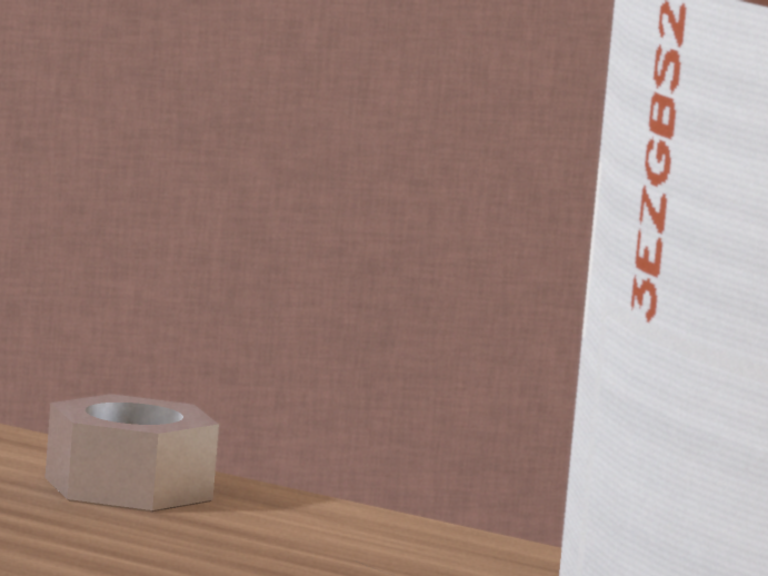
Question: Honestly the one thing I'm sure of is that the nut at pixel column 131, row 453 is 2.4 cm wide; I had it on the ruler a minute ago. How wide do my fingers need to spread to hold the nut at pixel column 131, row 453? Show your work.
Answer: Physical span = 2.4 cm (from the question)
Answer: 2.4 cm
